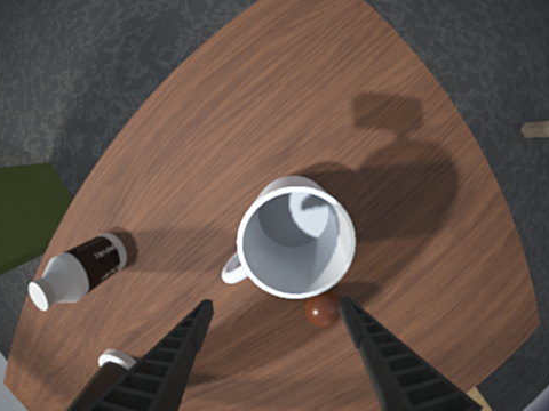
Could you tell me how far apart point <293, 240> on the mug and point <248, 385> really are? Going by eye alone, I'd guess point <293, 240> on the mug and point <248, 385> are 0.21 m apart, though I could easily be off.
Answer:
0.25 m.
